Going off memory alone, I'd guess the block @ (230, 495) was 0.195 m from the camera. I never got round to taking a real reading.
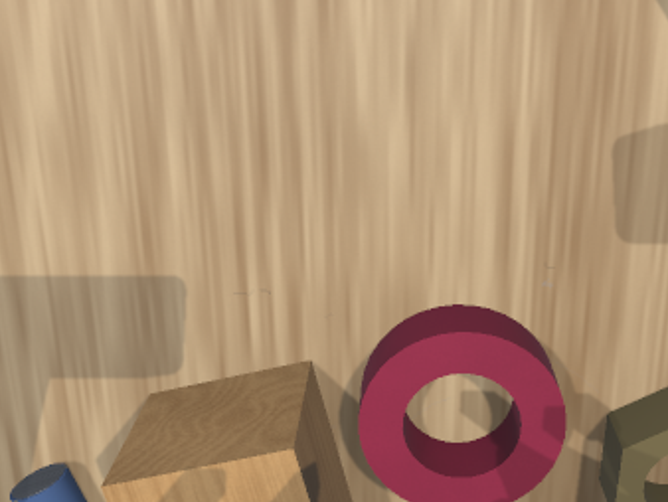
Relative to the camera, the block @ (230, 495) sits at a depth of 0.228 m.
